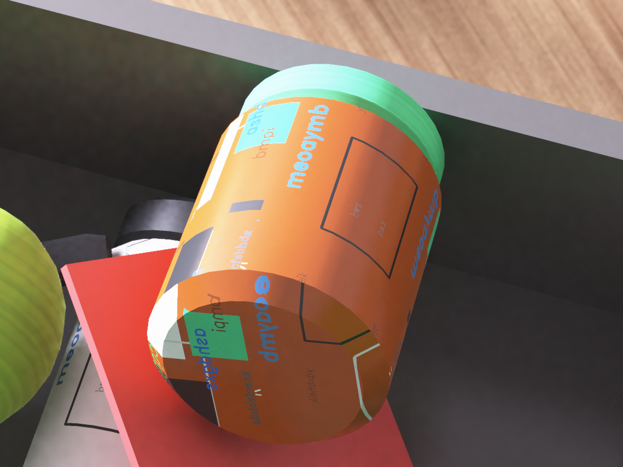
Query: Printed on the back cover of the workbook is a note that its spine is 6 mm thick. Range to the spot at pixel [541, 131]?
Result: 747 mm
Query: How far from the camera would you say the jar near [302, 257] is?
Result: 682 mm
